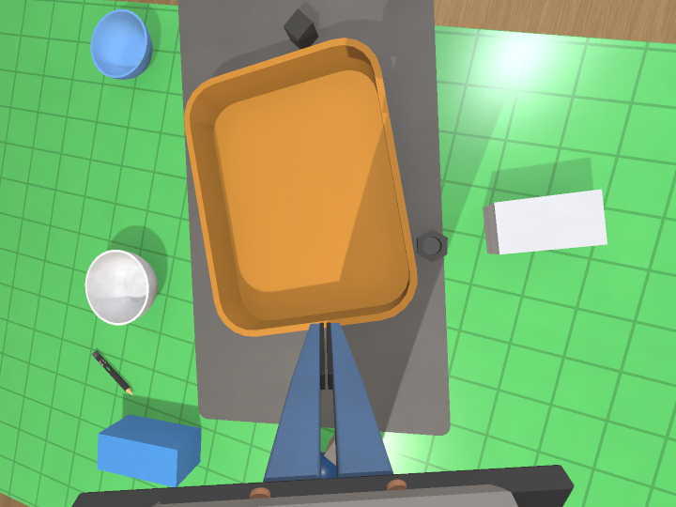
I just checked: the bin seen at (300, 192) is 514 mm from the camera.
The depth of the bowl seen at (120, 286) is 584 mm.
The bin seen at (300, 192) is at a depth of 514 mm.
